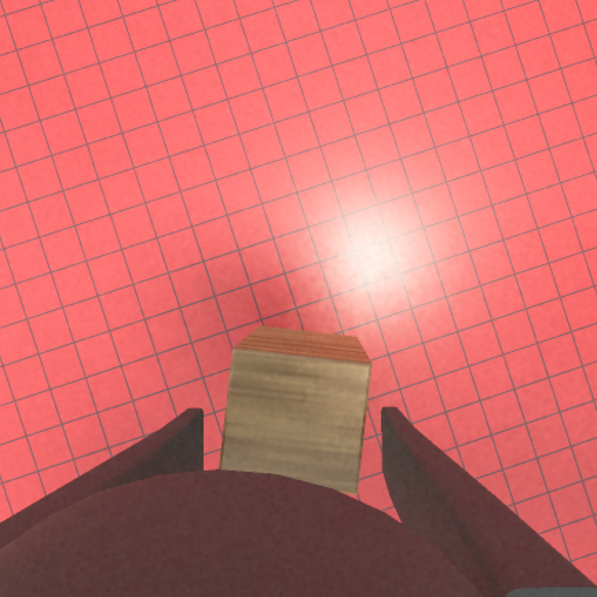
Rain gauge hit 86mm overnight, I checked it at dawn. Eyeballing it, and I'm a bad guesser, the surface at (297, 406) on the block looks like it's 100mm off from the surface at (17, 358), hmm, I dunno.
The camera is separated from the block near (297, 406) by 137mm.
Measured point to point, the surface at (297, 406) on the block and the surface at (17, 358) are 136mm apart.
